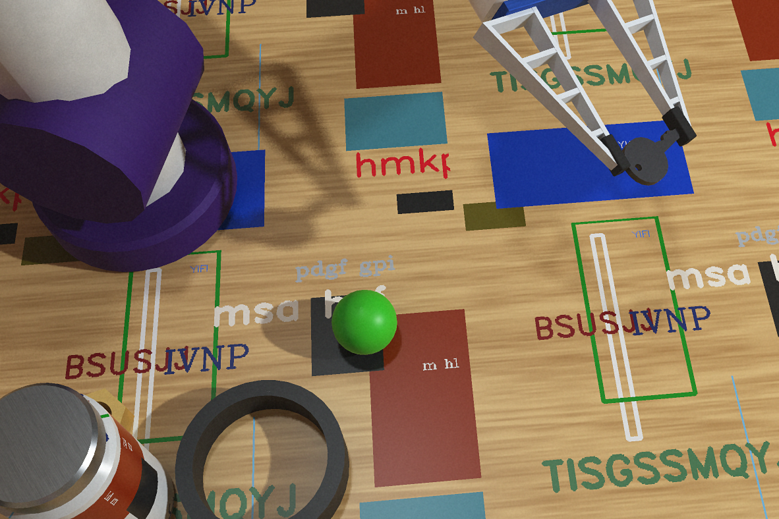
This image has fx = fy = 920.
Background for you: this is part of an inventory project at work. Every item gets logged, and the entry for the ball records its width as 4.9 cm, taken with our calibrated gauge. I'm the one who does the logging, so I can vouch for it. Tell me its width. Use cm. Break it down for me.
True size = 4.9 cm, as given
There's nothing to calculate: the width is 4.9 cm.
